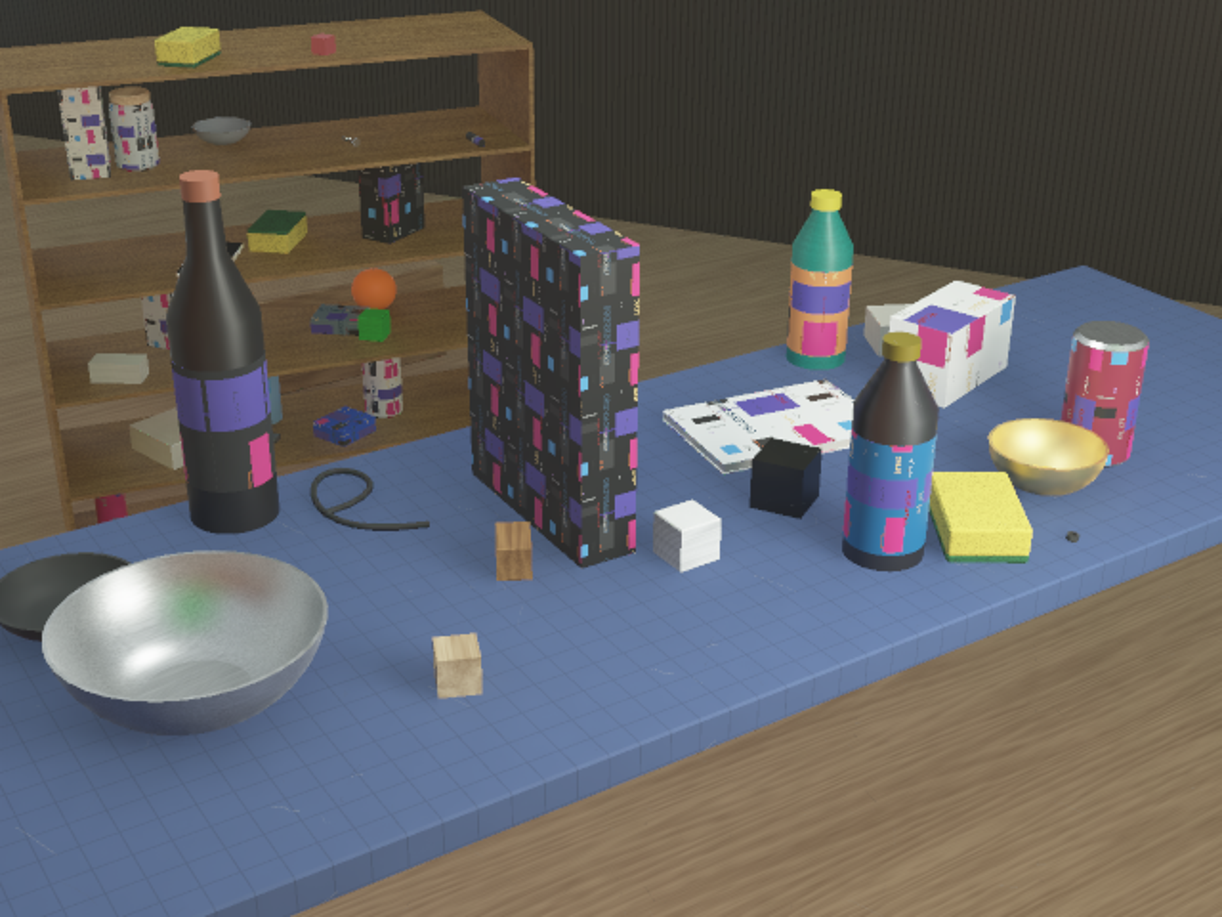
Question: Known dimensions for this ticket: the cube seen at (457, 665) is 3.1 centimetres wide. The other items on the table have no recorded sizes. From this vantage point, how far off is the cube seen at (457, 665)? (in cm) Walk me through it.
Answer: Actual span ≈ 3.1 cm (given)
Edge pixels: (434, 667), (479, 664)
Span in pixels = √((479 − 434)² + (667 − 664)²) = 45 px
Focal length ≈ 1660 px
Depth = focal length × actual span / span in pixels = 1660 × 3.1 / 45 = 114.4 cm
